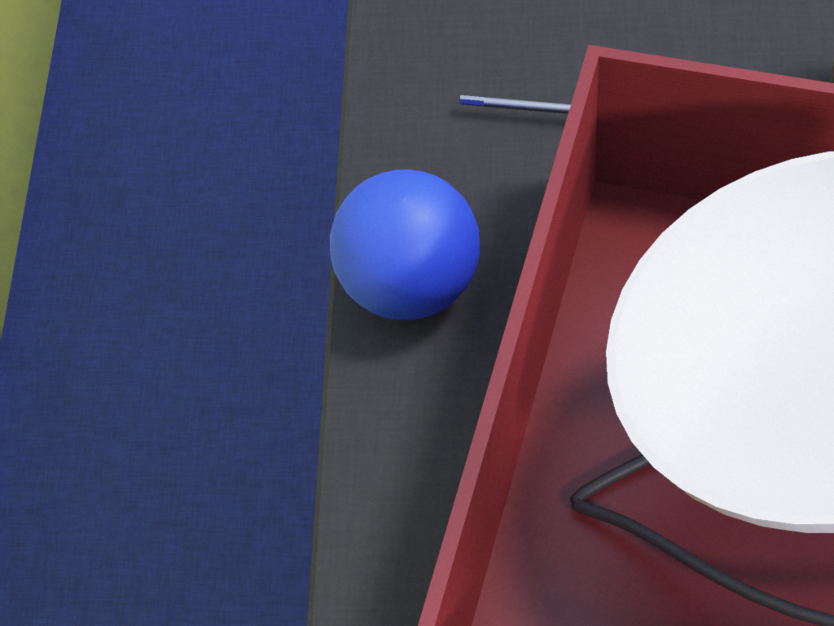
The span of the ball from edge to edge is 5.5 centimeters.
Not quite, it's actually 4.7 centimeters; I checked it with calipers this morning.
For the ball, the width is 4.7 centimeters.
